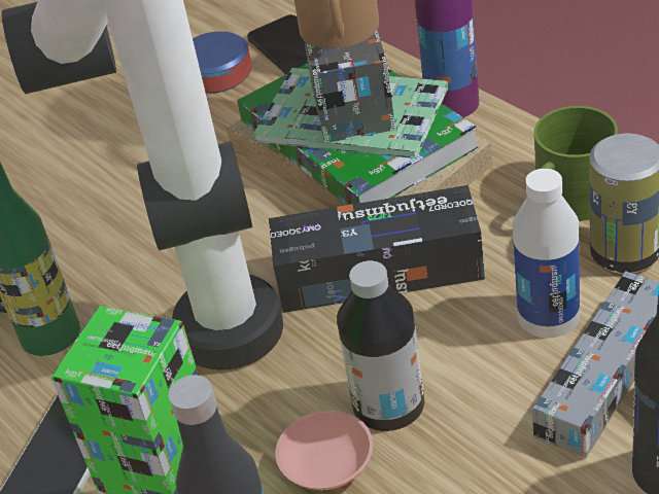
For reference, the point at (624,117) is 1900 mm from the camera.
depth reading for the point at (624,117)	1900 mm
